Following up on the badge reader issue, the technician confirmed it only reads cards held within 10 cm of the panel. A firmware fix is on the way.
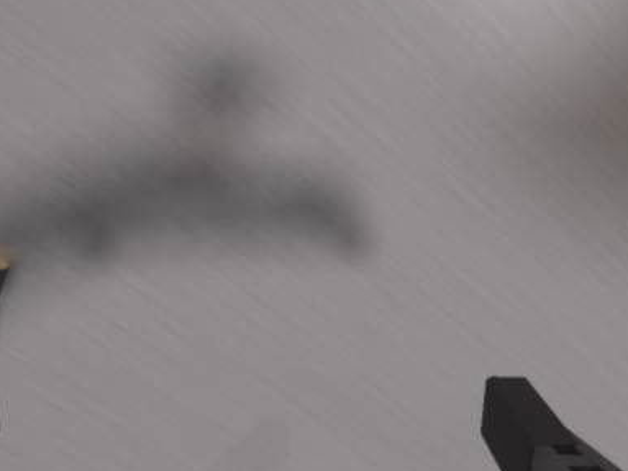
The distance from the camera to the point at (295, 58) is 18 cm.
